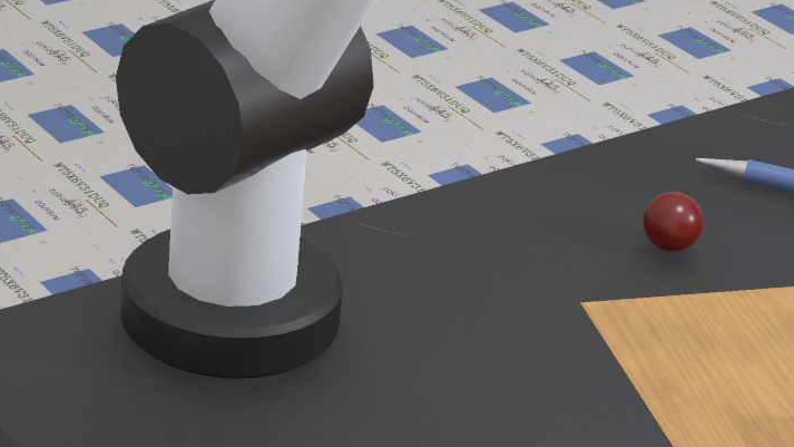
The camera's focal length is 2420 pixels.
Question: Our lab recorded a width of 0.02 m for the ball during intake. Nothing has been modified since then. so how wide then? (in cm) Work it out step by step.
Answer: Actual span = 2.0 cm (your figure)
So the width is 2.0 cm.
